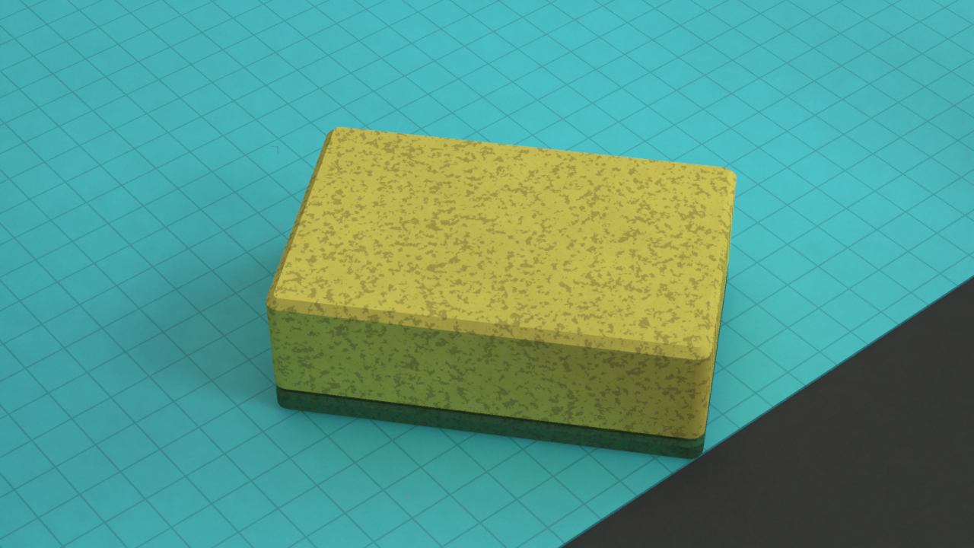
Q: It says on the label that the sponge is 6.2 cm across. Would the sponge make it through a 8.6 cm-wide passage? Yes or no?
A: yes
